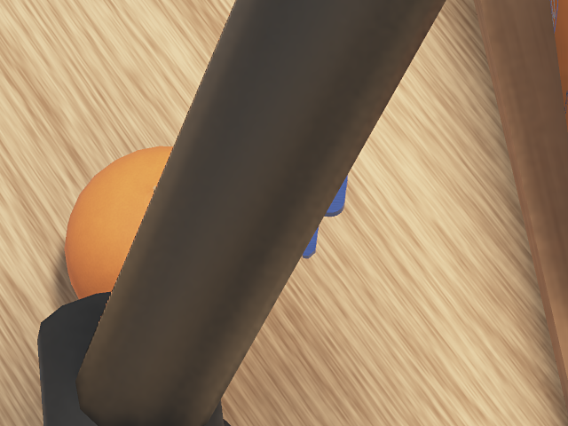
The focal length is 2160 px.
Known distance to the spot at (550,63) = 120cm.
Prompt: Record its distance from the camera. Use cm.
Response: 120

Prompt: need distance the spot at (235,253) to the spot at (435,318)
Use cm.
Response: 37.7

